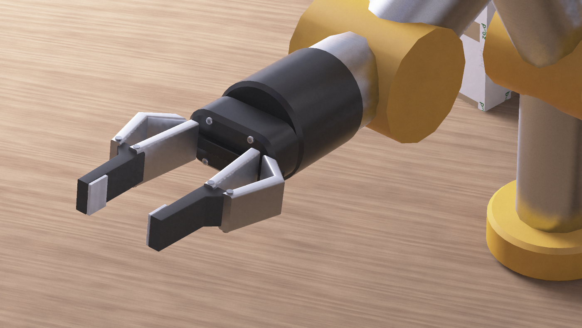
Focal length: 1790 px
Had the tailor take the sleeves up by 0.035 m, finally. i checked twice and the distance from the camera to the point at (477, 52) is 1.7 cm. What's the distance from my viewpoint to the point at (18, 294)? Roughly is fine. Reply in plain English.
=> The point at (18, 294) sits about 1.5 m away.
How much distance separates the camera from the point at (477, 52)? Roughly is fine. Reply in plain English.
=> 1.7 cm can't be right. It looks like about 1.7 m.
